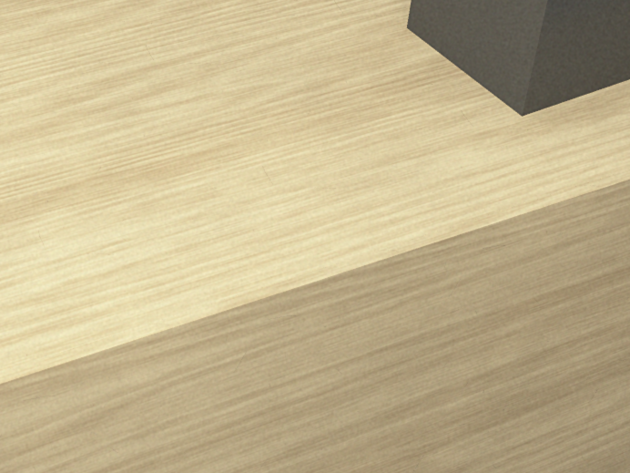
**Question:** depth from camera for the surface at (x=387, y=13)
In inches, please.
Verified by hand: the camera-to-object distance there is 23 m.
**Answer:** About 23.2 inches, going by the photo. Is 23 m a typo?

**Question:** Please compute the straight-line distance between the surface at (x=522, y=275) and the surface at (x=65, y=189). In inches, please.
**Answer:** 5.6 inches

